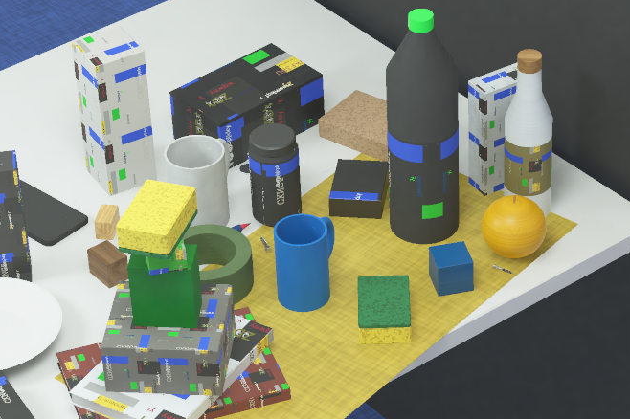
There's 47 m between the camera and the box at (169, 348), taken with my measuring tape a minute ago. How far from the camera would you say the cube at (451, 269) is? Close to 2.91 m.
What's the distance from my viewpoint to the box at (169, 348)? Roughly 2.71 m. The 47 m figure must have the wrong number or unit.
